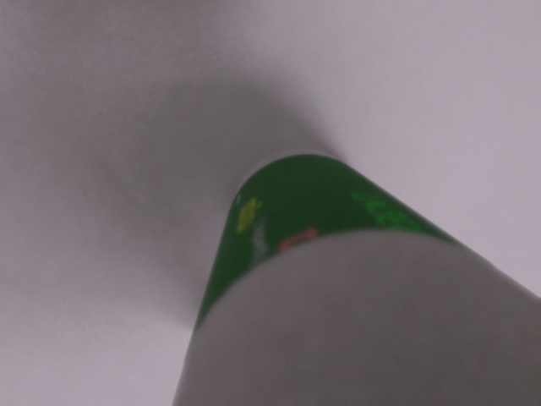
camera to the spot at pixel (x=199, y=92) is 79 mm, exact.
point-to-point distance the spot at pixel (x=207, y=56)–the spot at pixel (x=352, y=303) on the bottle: 72 mm
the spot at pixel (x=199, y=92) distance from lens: 79 mm
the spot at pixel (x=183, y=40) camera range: 76 mm
